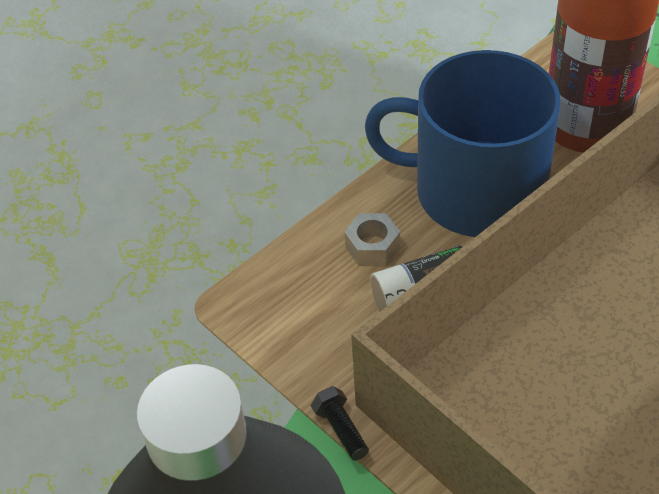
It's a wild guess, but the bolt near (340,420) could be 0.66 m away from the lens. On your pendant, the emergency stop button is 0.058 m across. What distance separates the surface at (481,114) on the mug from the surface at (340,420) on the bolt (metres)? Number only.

0.258

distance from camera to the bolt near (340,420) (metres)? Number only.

0.662

